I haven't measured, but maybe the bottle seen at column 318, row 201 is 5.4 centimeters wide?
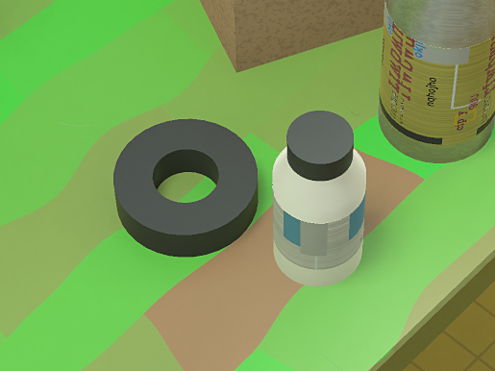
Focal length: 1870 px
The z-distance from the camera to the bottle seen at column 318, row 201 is 84.2 centimeters.
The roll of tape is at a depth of 89.1 centimeters.
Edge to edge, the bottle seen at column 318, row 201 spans 4.2 centimeters.
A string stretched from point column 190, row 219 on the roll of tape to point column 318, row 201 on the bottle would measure 8.1 centimeters.
